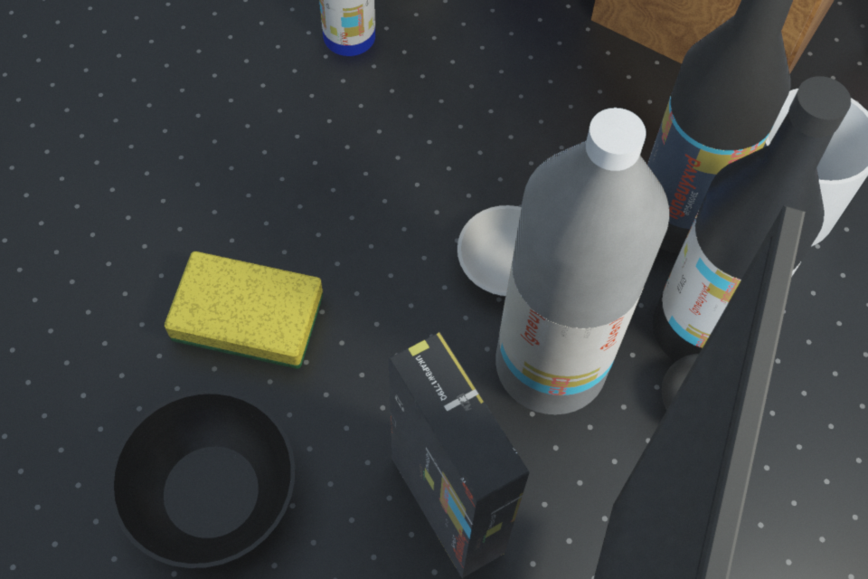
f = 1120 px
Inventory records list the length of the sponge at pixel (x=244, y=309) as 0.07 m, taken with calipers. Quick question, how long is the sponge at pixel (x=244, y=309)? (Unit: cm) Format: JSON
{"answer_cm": 7}

